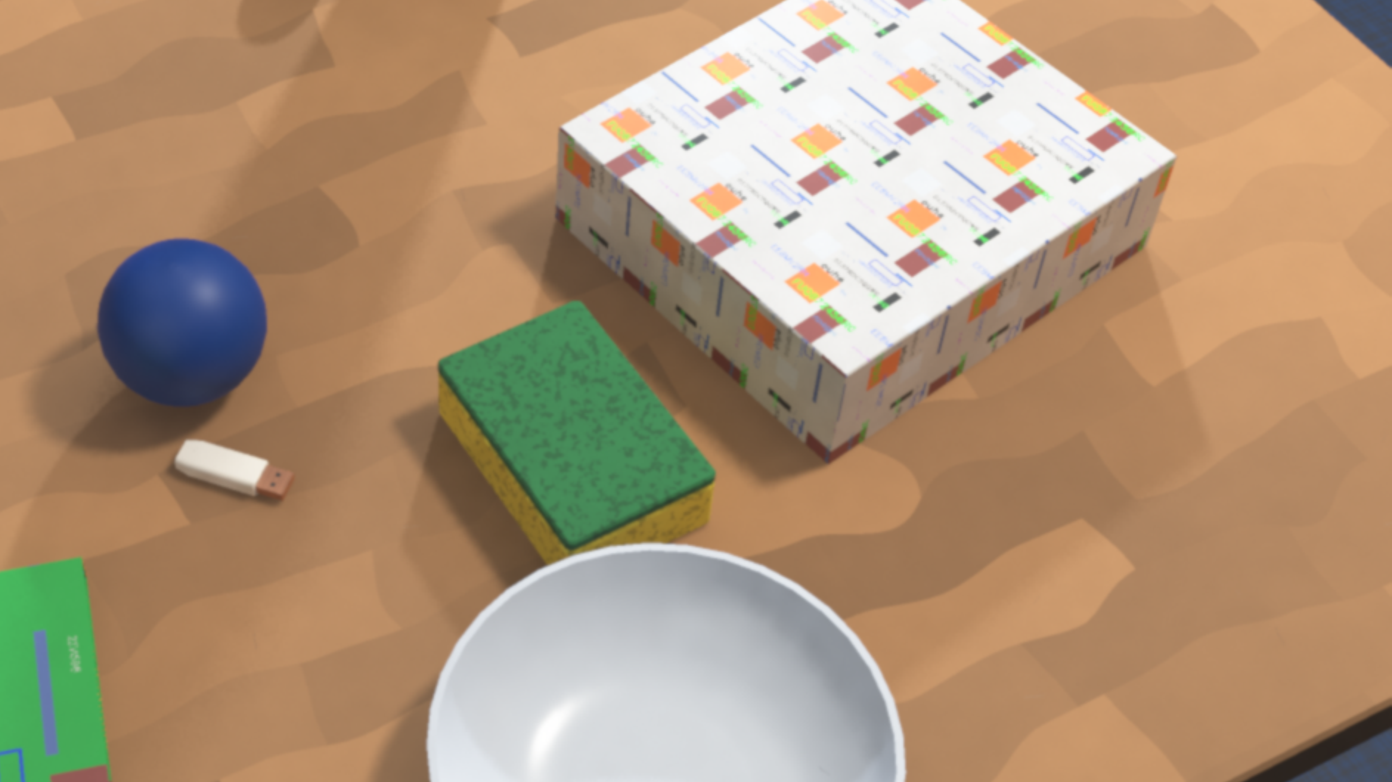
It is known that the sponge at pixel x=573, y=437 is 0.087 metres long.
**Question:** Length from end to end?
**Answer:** 0.087 metres

